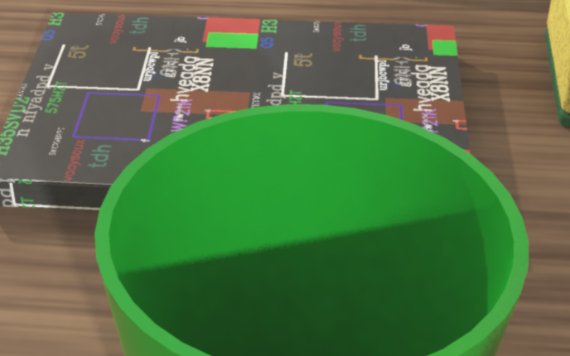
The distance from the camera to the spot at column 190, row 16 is 52.7 centimeters.
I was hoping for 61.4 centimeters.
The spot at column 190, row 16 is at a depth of 52.7 centimeters.
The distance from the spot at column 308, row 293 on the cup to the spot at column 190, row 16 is 25.2 centimeters.
